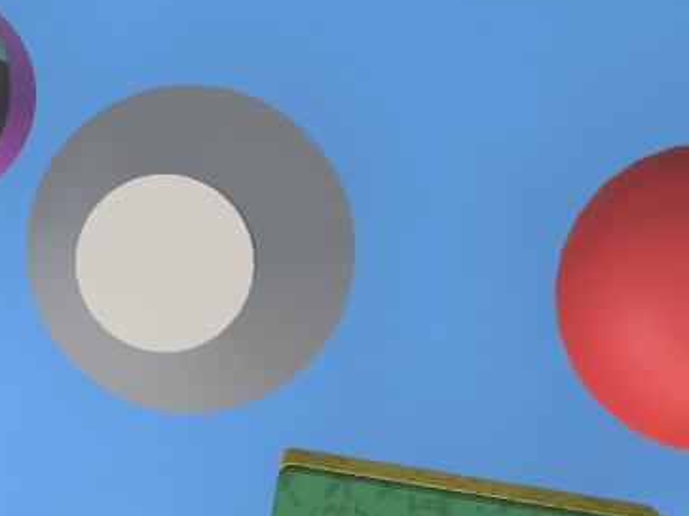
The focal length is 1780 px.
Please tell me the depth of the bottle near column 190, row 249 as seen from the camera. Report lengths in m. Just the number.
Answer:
0.299
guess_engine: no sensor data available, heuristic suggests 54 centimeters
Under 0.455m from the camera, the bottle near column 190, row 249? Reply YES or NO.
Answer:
YES
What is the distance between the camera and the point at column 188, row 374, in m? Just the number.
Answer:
0.339
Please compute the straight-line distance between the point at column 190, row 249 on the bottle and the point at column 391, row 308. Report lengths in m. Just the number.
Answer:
0.194
